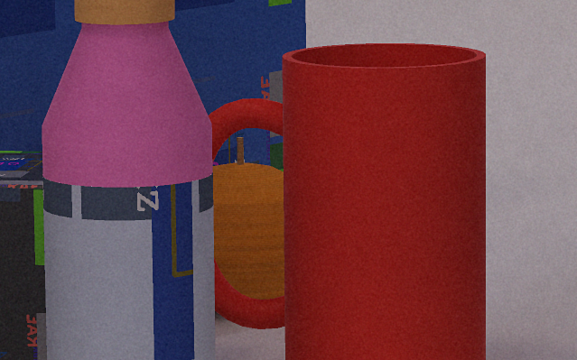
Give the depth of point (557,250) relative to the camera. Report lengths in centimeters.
The camera is separated from point (557,250) by 129.2 centimetres.
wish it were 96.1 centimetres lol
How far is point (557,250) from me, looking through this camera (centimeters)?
The depth at point (557,250) is 129.2 centimetres.
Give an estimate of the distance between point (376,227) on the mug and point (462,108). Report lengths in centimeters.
As the crow flies, point (376,227) on the mug to point (462,108) is 4.7 centimetres.
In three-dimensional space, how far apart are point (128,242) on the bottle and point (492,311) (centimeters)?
The vector from point (128,242) on the bottle to point (492,311) has a length of 27.8 centimetres.
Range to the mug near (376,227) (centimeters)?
The z-distance from the camera to the mug near (376,227) is 99.8 centimetres.
